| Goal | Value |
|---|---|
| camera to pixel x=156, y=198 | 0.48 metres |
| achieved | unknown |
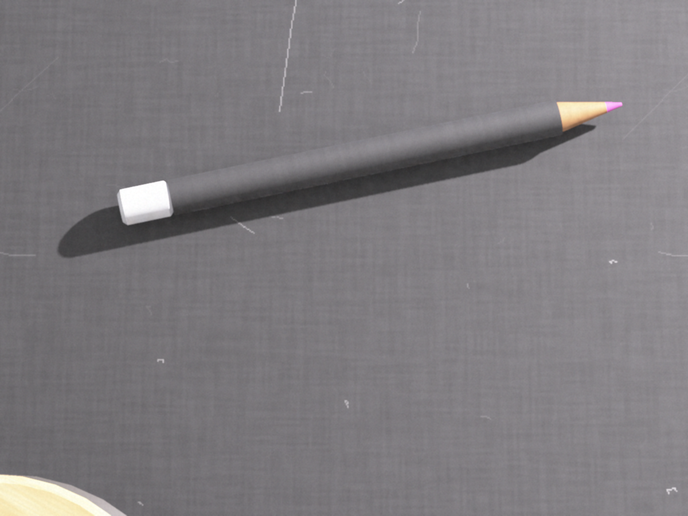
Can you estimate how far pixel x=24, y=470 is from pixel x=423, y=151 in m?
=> about 0.134m
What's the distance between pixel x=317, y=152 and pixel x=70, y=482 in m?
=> about 0.108m
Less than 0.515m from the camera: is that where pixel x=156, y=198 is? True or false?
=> false
